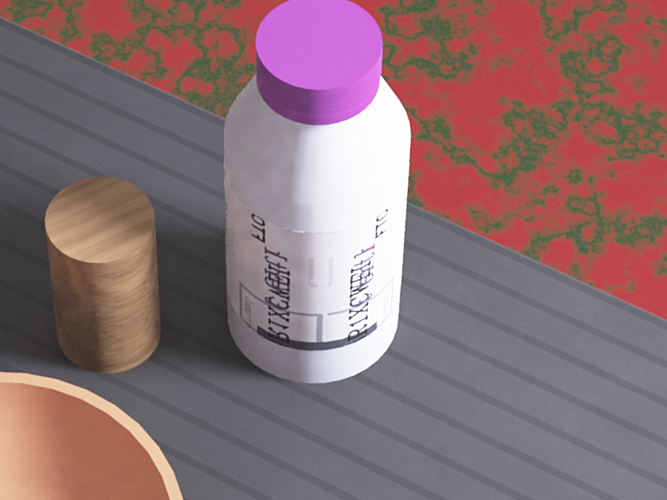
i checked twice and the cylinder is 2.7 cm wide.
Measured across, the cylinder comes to 2.7 cm.
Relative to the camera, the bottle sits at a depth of 63.1 cm.
